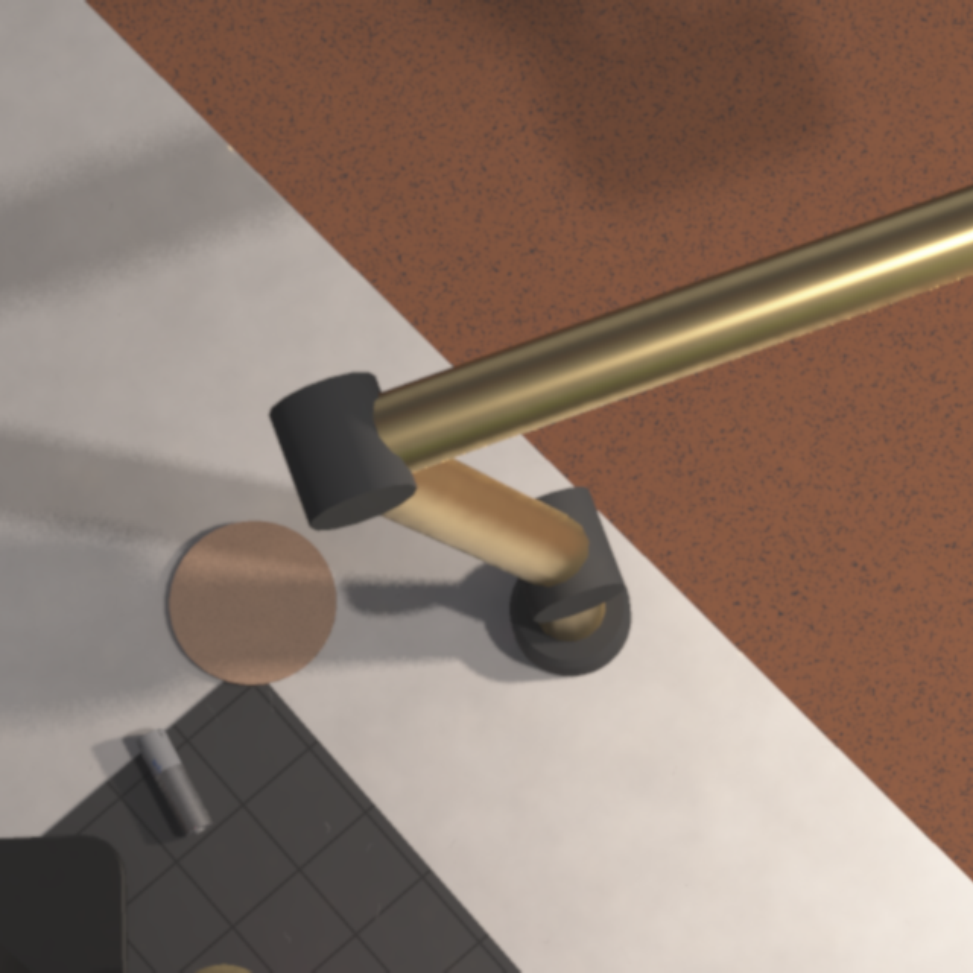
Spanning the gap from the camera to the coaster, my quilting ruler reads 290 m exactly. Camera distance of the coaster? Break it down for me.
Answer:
290 m can't be right, so I'll go by the picture.
True size ≈ 9.9 cm
Edges: (194, 661), (310, 545)
Size in pixels = √((310 − 194)² + (661 − 545)²) = 164 px
Focal length ≈ 4780 px
Depth = focal length × true size / size in pixels = 4780 × 9.9 / 164 = 288.5 cm
